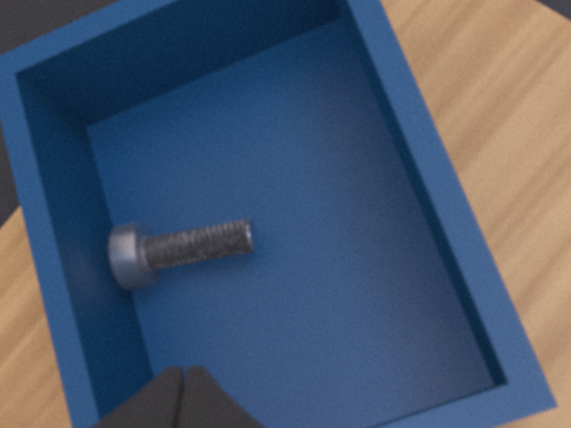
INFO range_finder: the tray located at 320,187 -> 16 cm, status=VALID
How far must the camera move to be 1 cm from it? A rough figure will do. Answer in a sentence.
That would be 15 cm.

